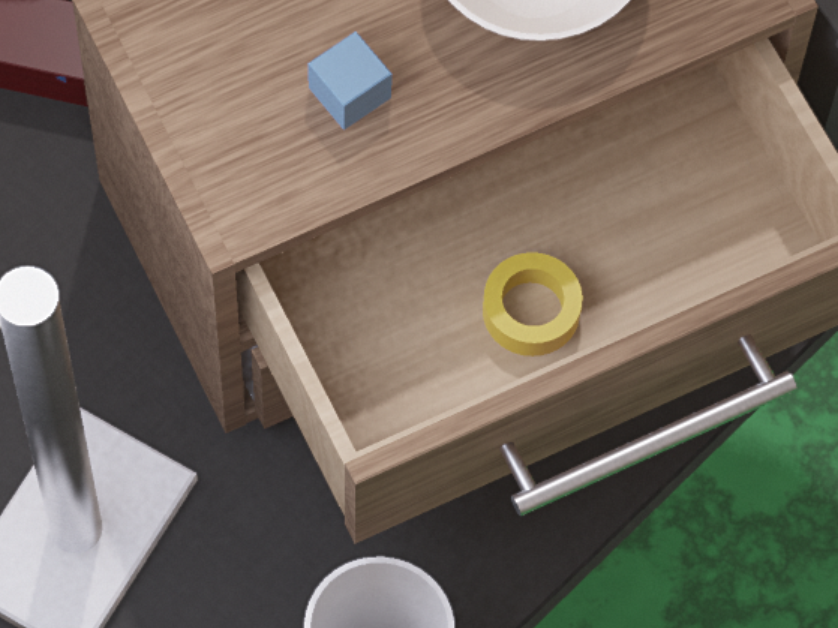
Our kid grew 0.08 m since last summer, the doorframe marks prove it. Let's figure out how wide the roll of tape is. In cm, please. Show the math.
Depth ≈ 181.1 cm
Edge pixels: (483, 304), (580, 304)
Size in pixels = 580 − 483 = 97 px
Focal length ≈ 3520 px
True size = depth × size in pixels / focal length = 181.1 × 97 / 3520 = 5.0 cm
